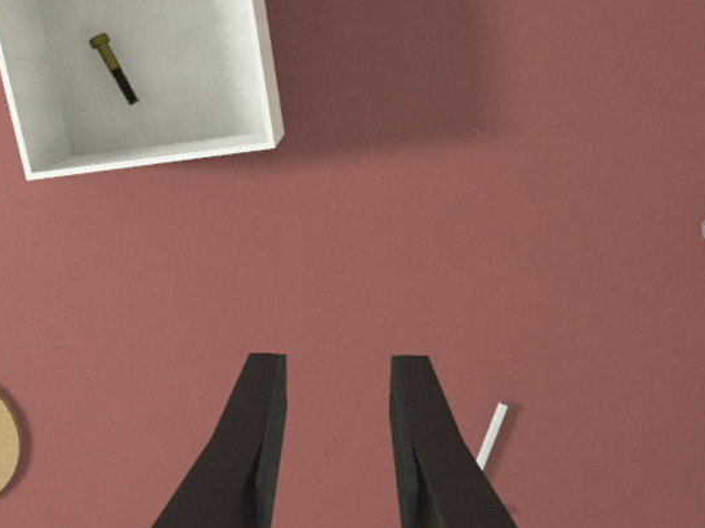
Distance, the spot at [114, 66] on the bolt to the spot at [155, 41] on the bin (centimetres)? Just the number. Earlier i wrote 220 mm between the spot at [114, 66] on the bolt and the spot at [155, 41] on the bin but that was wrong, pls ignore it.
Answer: 2.3
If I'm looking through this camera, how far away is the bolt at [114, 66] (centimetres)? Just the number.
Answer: 38.7
